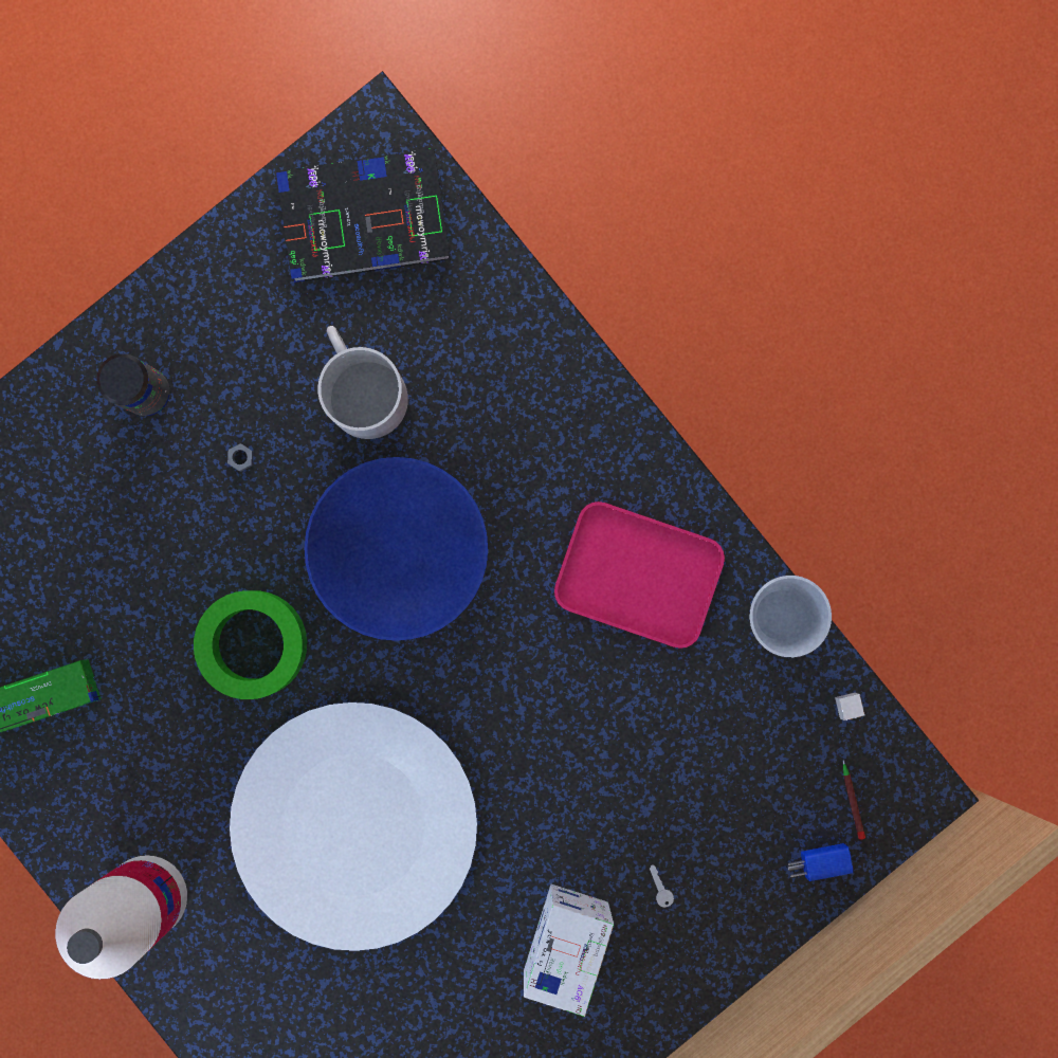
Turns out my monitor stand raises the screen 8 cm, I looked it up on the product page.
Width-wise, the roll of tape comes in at 12 cm.
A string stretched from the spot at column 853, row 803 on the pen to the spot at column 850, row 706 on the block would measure 11 cm.
